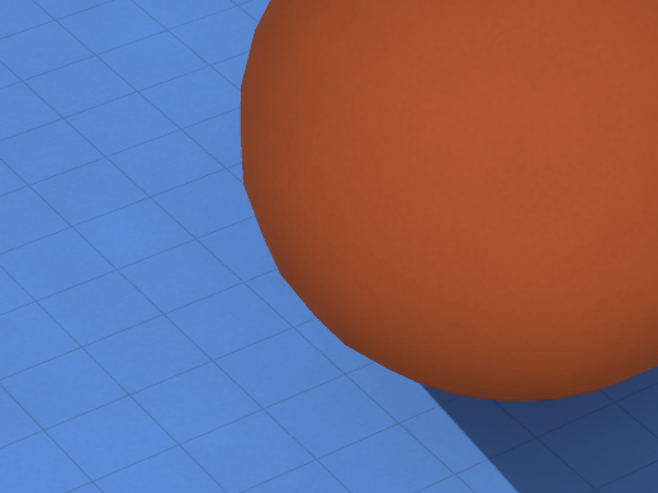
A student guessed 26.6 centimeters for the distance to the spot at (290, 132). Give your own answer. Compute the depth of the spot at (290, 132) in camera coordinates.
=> It's about 39.5 centimeters away.
